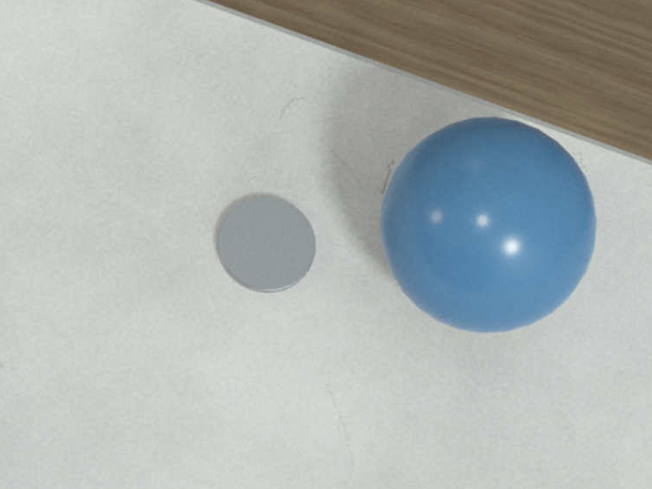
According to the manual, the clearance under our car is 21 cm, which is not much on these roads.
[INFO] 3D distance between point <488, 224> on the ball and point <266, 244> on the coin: 5.5 cm
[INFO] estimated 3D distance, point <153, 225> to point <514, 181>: 7.8 cm
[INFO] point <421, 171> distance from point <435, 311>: 2.8 cm
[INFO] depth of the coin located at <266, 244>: 54.4 cm
